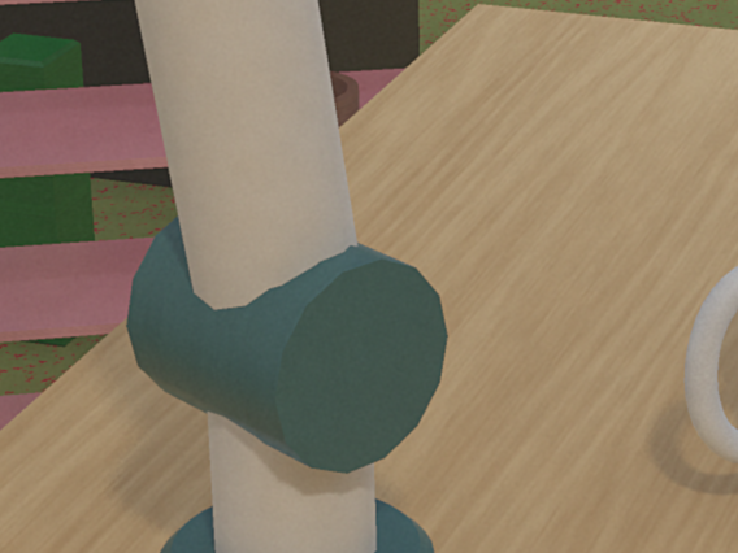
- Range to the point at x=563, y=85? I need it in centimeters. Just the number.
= 121
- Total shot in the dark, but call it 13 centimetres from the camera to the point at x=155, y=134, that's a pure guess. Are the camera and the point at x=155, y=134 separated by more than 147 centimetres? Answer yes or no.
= yes
